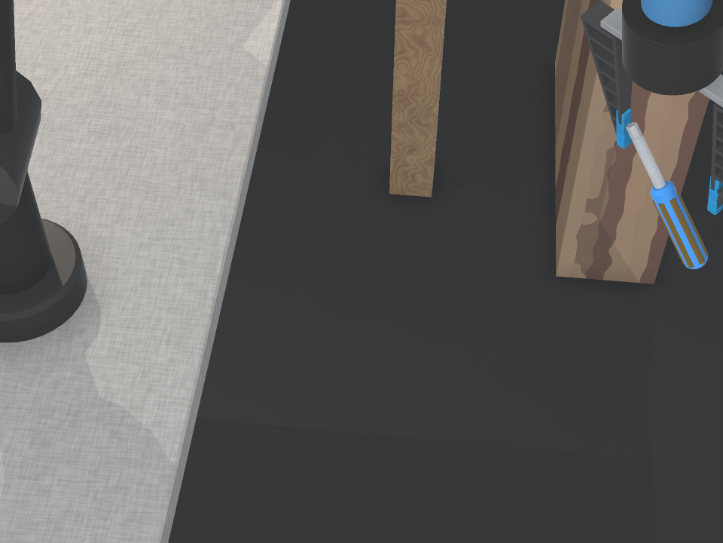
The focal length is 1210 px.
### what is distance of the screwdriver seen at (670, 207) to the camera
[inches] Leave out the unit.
34.8

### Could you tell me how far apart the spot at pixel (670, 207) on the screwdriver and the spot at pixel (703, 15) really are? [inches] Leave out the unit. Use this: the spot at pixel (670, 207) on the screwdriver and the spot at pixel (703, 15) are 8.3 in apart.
8.3

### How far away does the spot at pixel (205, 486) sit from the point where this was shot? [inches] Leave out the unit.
73

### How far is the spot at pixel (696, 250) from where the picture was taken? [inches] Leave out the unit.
36.2

